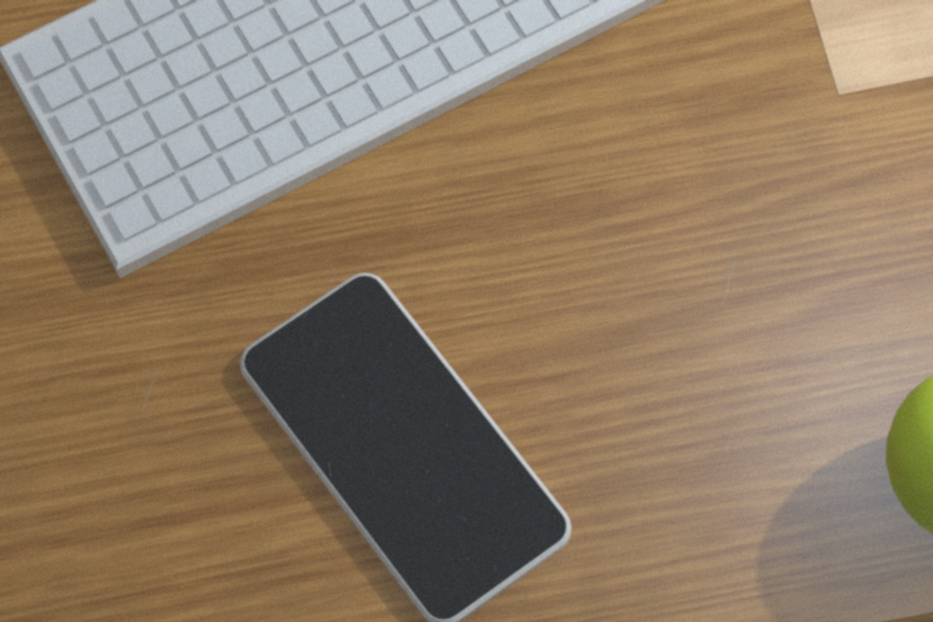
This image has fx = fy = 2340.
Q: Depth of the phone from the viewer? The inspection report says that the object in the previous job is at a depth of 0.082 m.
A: 1.03 m
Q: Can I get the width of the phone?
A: 0.077 m
